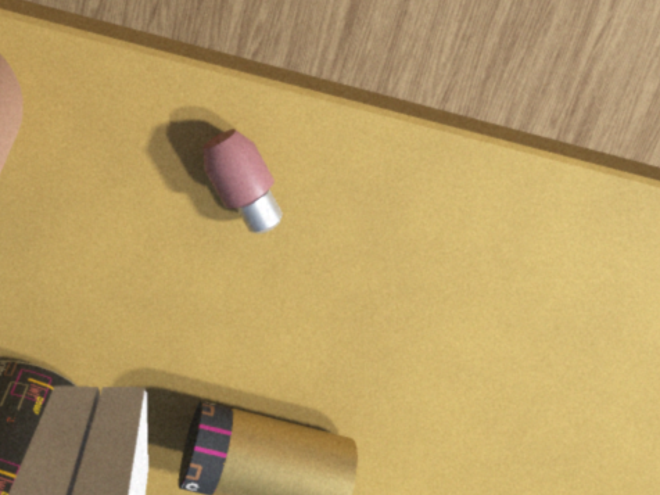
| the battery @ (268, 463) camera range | 13.1 in |
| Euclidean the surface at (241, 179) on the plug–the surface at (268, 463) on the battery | 4.1 in |
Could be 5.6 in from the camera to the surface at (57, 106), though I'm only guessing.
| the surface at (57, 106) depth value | 12 in |
